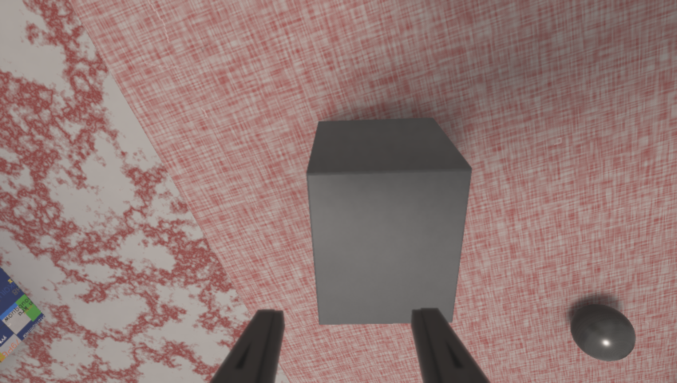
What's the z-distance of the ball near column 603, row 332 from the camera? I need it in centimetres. ~26.2 cm.
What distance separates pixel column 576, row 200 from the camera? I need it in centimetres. ~25.2 cm.
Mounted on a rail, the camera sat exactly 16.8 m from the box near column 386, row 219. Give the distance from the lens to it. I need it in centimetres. I think there's been a mix-up: it looks like 16.8 cm, not 16.8 m.
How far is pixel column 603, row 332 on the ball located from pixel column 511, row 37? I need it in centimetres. ~21.2 cm.
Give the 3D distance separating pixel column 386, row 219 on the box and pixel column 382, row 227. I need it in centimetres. ~0.5 cm.
